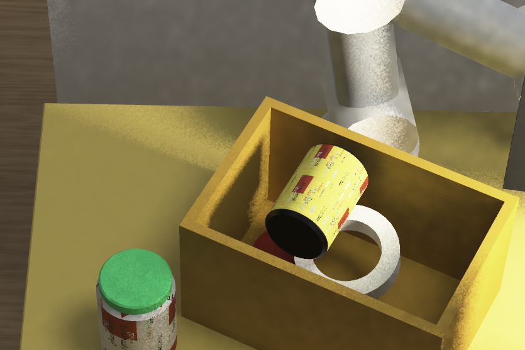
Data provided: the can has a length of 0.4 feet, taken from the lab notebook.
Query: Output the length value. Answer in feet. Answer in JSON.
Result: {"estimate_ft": 0.4}
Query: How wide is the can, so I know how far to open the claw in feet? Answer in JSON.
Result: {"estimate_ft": 0.2}
